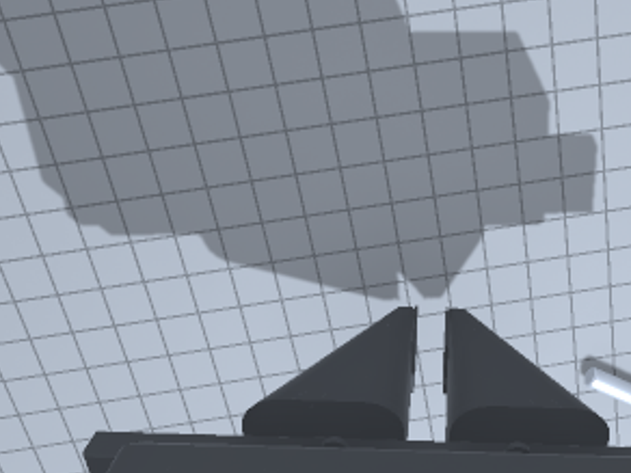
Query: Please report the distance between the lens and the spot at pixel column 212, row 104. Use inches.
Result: ~6.2 in.
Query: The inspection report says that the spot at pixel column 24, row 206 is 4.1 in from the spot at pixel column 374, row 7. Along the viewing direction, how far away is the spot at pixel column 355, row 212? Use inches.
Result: ~6.3 in.
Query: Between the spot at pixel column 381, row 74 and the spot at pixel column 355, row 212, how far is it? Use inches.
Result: ~1.5 in.
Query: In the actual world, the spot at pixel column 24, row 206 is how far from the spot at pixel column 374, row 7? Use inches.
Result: 4.1 in.
